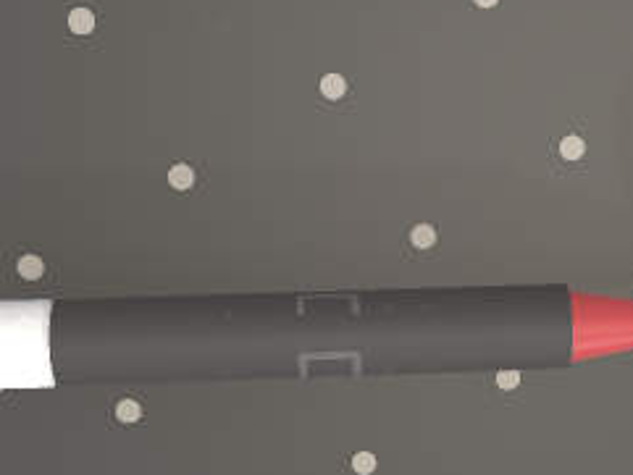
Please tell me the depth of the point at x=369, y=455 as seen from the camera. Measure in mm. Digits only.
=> 235
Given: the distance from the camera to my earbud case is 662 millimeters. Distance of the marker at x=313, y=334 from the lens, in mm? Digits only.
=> 218
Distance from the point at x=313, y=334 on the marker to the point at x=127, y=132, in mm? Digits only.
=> 43
